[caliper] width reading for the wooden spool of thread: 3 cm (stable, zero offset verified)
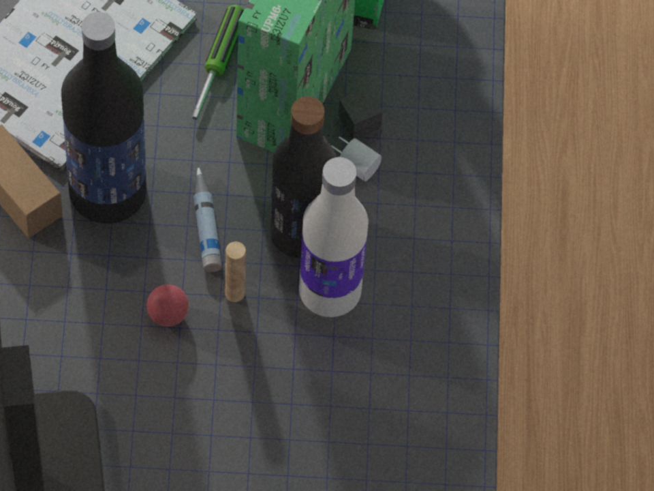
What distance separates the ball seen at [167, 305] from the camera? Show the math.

True size: about 3.9 cm
Opposite edges: (147, 305), (188, 305)
Size in pixels = 188 - 147 = 41 px
Focal length: about 3040 px
Depth = focal length * true size / size in pixels = 3040 * 3.9 / 41 = 289.2 cm
